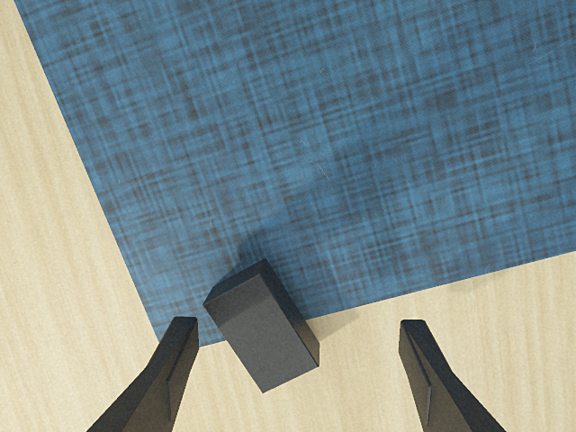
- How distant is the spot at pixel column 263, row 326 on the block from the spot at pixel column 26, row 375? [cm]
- about 12.6cm
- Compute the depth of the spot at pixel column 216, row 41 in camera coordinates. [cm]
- about 17.4cm
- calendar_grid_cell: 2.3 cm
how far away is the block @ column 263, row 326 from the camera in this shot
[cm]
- about 18.2cm
